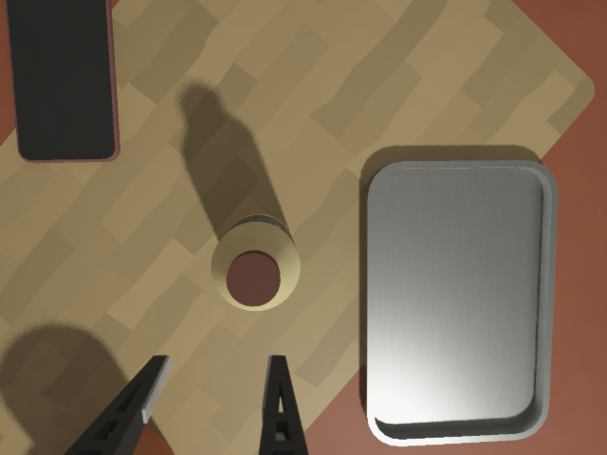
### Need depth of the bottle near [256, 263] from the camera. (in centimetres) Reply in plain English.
Somewhere near 25.1 centimeters.

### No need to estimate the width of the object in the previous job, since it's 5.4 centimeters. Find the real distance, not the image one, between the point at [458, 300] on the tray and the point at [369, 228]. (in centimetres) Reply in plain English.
10.2 centimeters

